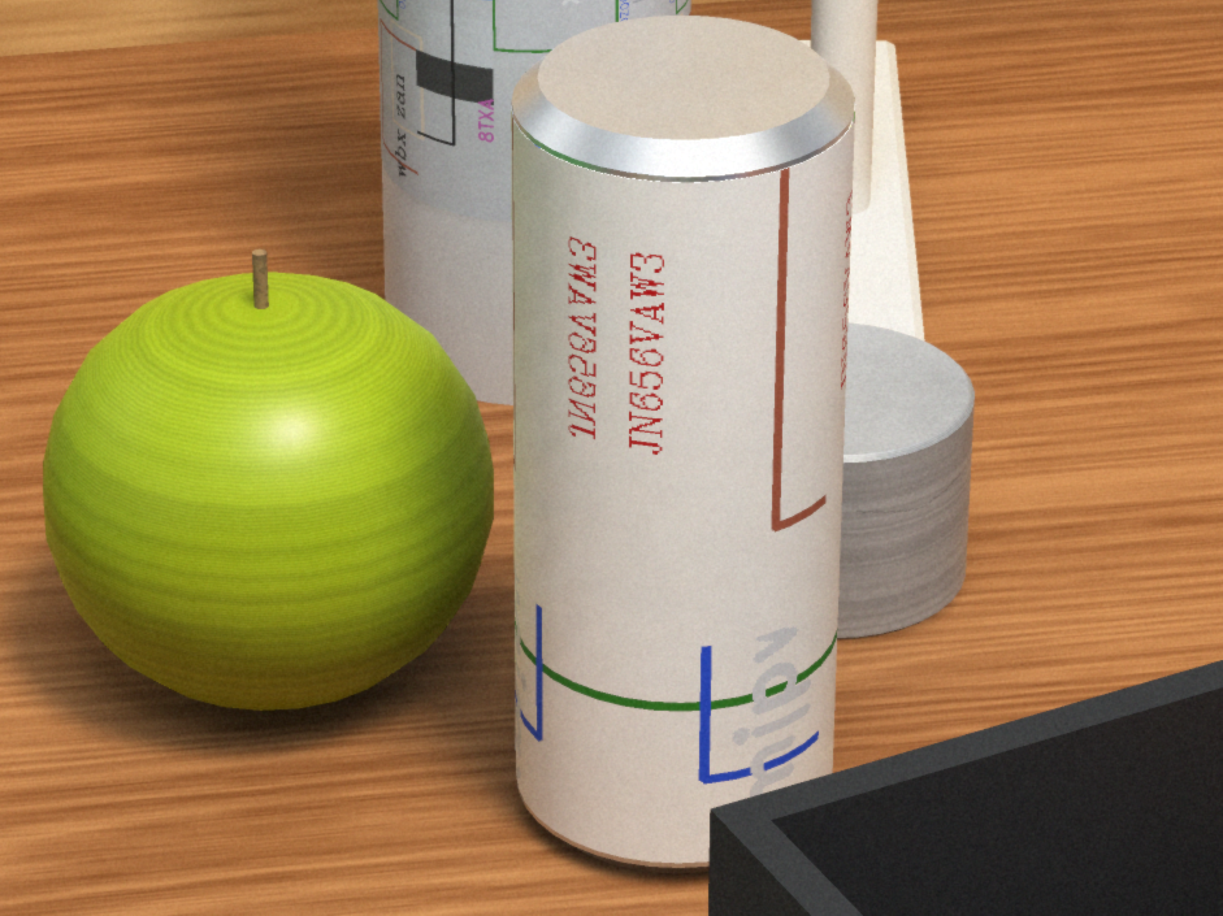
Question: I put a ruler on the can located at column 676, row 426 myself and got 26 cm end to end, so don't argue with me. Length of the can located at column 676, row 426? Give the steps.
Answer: Actual size = 26.0 cm (as stated)
There's nothing to calculate: the length is 26.0 cm.
